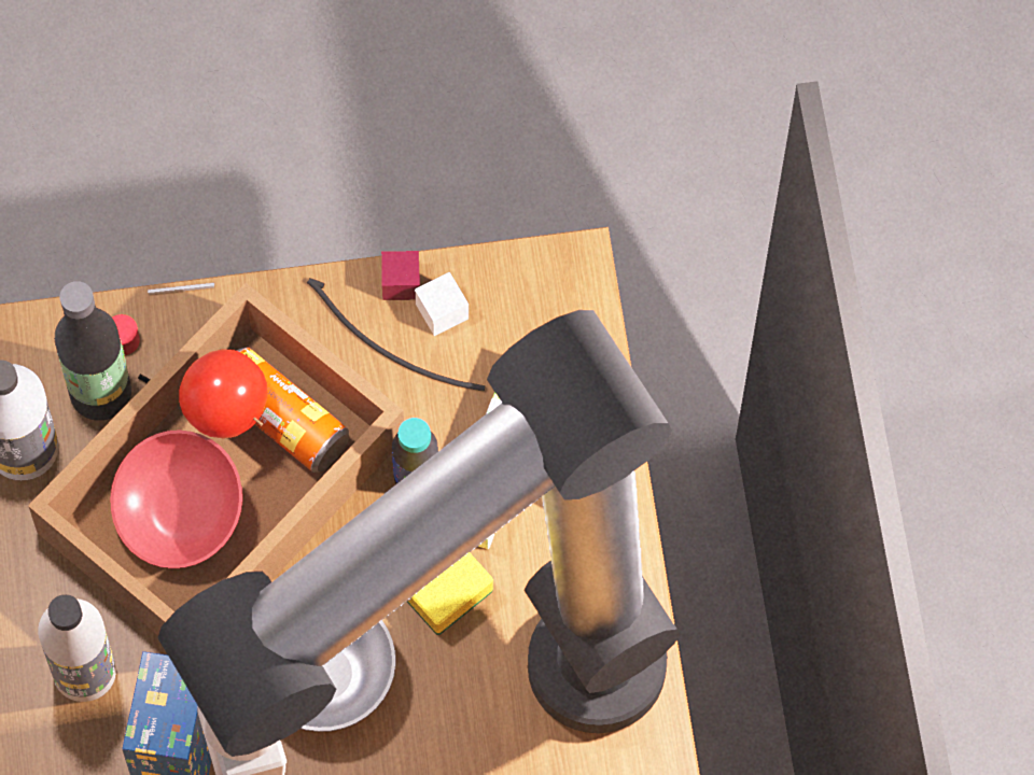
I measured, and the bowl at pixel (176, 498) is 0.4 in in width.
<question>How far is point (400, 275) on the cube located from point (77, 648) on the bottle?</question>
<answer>1.7 ft</answer>
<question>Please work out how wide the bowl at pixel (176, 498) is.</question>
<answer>Roughly 0.4 ft. The 0.4 in figure must have the wrong number or unit.</answer>
